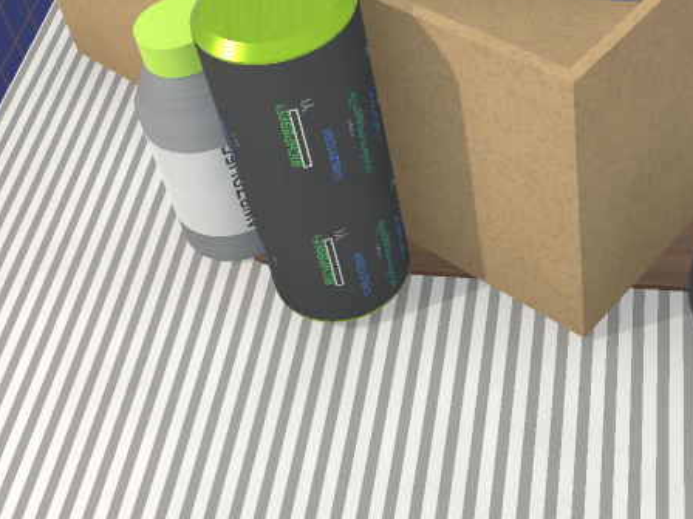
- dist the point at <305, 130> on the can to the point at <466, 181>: 6.9 cm
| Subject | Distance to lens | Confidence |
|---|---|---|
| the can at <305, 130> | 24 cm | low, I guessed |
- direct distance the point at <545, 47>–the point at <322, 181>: 18.1 cm
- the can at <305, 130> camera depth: 38.2 cm
